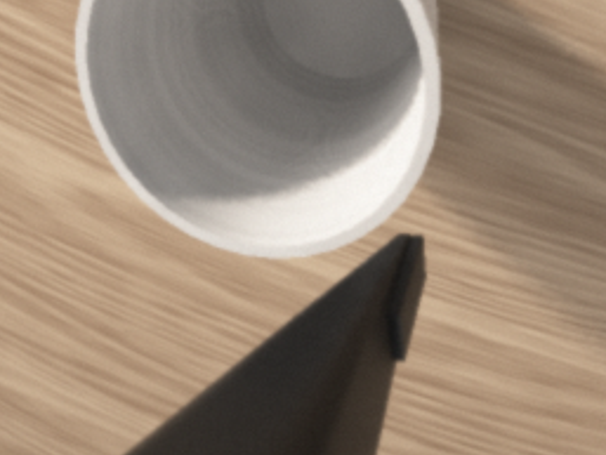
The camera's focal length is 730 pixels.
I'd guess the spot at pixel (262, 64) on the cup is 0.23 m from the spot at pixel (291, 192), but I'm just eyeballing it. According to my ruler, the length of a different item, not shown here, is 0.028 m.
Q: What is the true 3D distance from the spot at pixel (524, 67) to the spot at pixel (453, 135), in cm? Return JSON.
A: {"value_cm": 3.2}
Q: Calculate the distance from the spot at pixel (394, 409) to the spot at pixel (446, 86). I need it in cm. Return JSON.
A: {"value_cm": 13.9}
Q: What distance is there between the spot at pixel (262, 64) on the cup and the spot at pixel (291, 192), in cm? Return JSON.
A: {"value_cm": 5.3}
